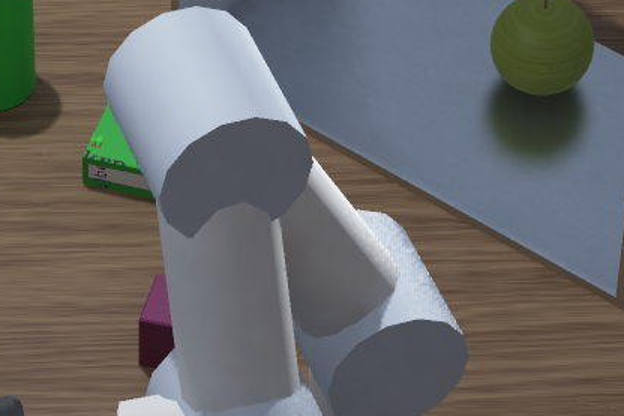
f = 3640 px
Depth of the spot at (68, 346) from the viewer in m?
2.49 m
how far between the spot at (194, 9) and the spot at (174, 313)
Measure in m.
0.18 m
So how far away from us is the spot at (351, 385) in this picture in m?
2.23 m
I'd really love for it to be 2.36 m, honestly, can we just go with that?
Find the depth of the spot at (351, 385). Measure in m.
2.23 m
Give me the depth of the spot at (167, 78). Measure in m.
2.07 m
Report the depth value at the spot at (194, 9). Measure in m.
2.1 m
